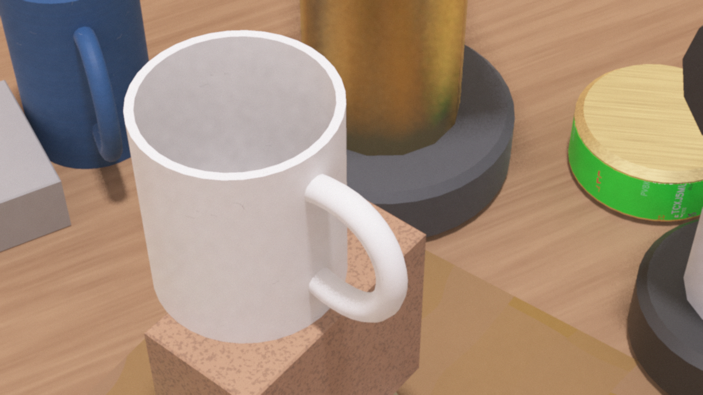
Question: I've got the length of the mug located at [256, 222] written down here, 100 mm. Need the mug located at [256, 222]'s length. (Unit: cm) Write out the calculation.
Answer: True size = 10.0 cm (given)
So the length is 10.0 cm.
